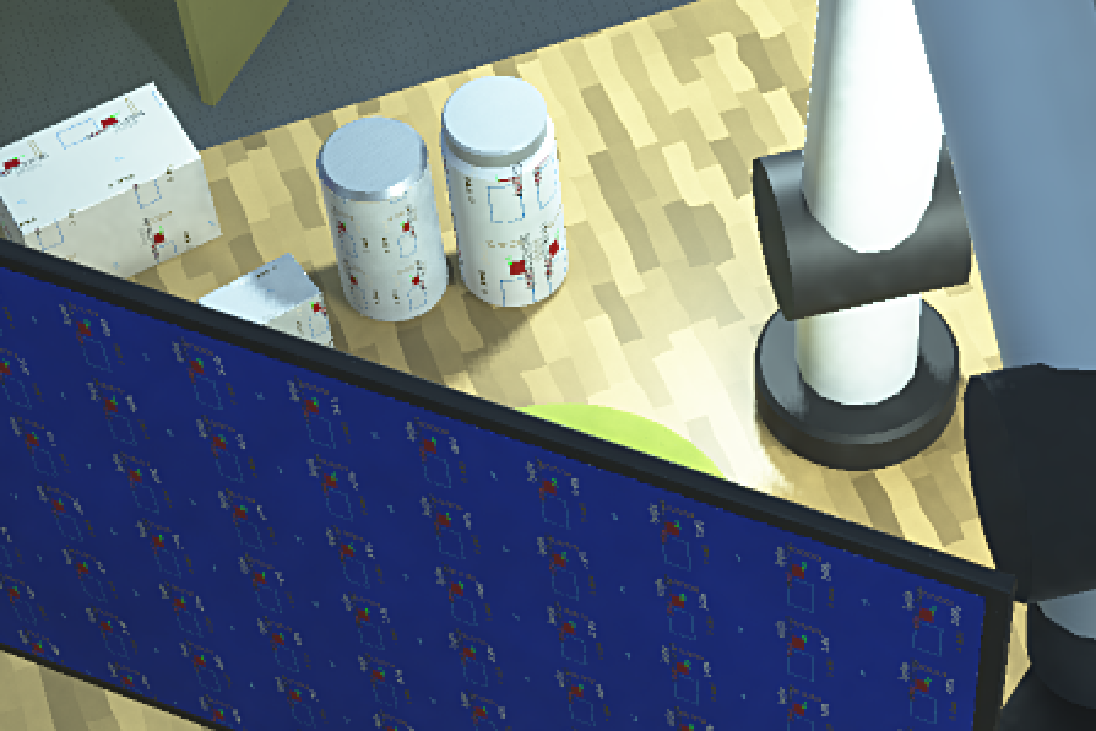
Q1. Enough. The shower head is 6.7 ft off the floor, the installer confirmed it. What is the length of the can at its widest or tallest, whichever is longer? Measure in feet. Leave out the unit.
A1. 0.4

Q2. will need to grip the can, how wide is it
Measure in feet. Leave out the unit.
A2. 0.2

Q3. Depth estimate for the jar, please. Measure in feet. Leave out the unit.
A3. 5.5

